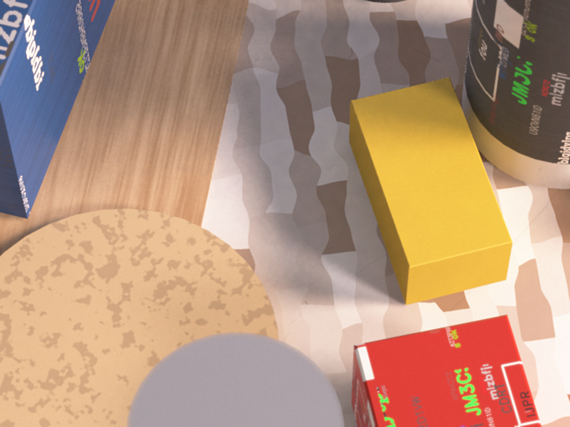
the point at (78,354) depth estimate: 62.3 centimeters
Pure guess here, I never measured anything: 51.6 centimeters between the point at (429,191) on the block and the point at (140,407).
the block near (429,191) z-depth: 62.8 centimeters
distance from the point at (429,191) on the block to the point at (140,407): 34.7 centimeters
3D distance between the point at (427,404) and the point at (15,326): 13.3 centimeters
